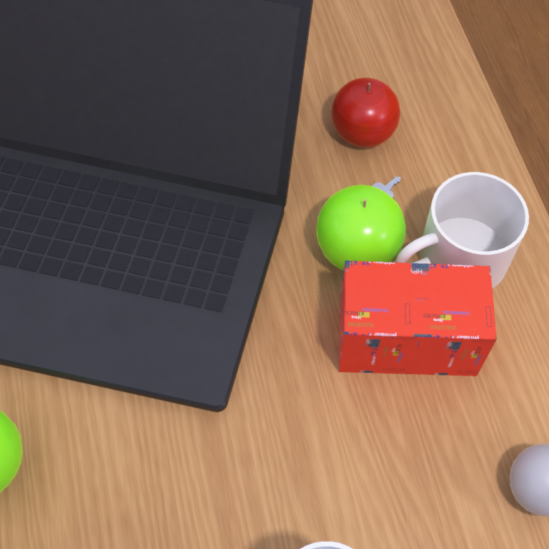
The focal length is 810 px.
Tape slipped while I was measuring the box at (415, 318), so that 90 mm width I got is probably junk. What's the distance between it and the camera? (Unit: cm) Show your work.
Real size ≈ 12.5 cm
Edges: (340, 316), (494, 320)
Size in the image = √((494 − 340)² + (320 − 316)²) = 154 px
Distance = focal length × real size / size in the image = 810 × 12.5 / 154 = 65.7 cm
